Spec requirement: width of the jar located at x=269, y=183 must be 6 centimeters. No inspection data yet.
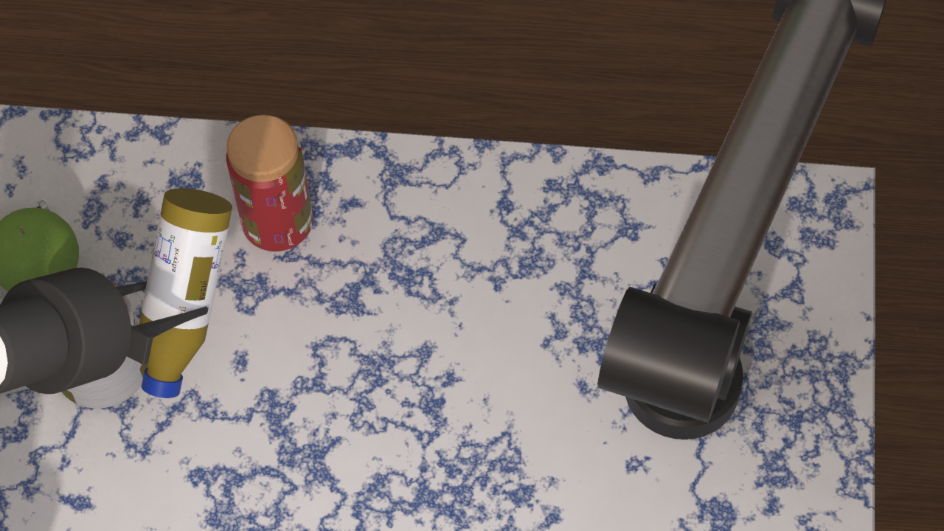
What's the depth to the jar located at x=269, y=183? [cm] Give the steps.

Physical span ≈ 6.3 cm
Edges: (233, 191), (305, 175)
Span in the image = sqrt((305 - 233)^2 + (191 - 175)^2) = 74 px
Focal length ≈ 2040 px
Distance from the camera = focal length * physical span / span in the image = 2040 * 6.3 / 74 = 173.7 cm
